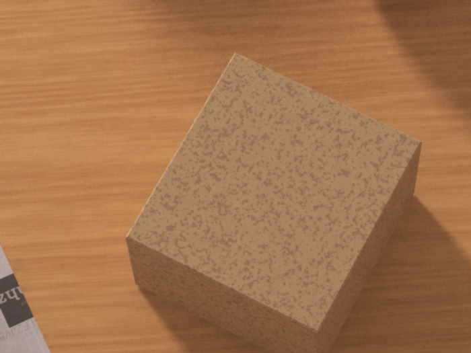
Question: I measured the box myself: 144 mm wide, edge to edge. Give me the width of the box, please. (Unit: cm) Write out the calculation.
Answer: Actual span = 14.4 cm (given)
So the width is 14.4 cm.
